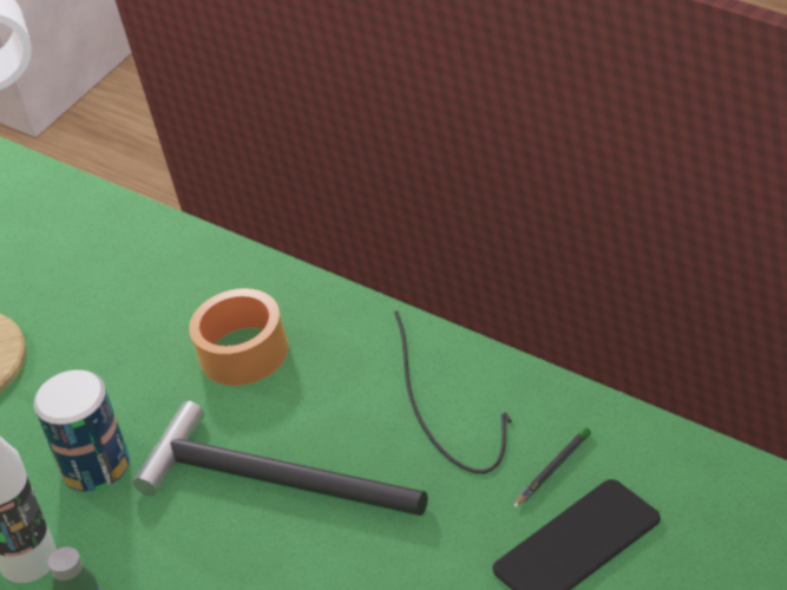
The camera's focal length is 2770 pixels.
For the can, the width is 0.07 m.
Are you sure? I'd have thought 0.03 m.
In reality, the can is 0.07 m wide.
